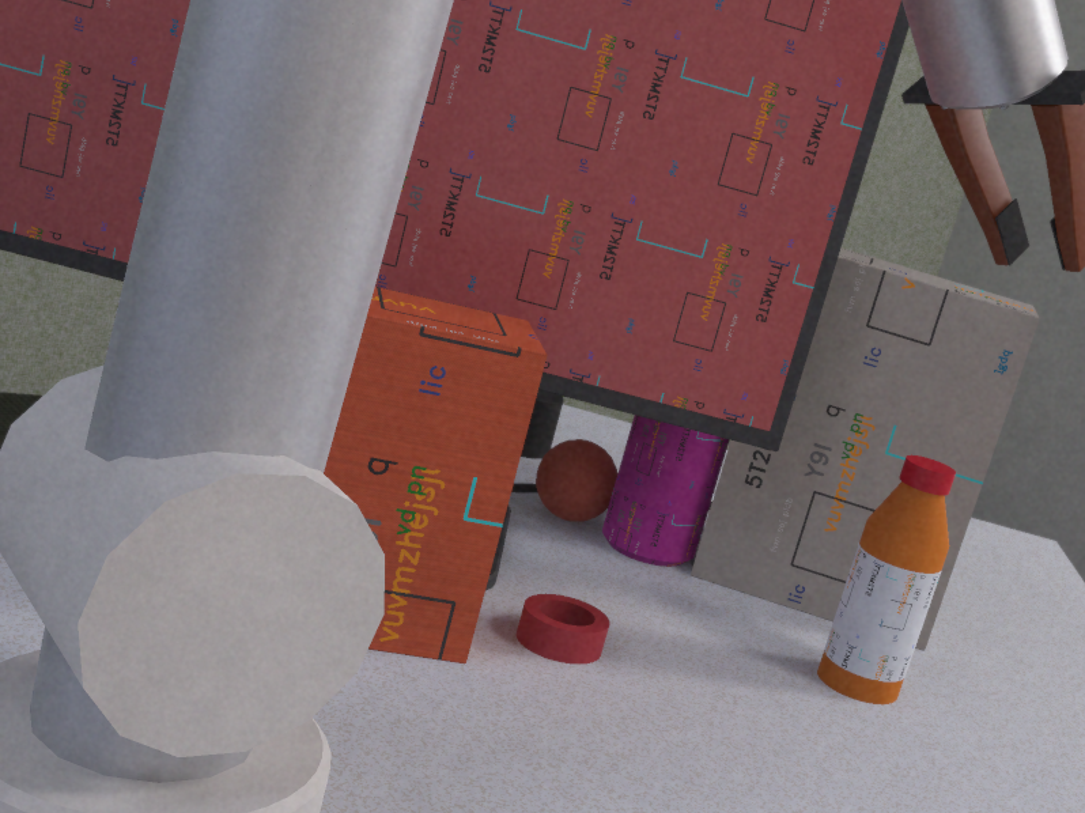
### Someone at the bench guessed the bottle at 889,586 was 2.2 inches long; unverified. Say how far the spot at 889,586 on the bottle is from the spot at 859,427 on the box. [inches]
5.5 inches

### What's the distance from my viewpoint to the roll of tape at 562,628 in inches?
32.3 inches

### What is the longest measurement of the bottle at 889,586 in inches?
5.8 inches

